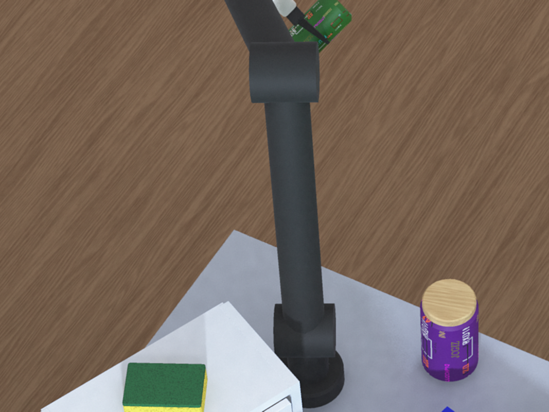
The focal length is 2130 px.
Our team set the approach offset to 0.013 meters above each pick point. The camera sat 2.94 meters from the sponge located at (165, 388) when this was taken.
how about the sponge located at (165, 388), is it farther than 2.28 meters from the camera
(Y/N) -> Y.
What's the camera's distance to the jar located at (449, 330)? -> Approx. 3.12 meters.
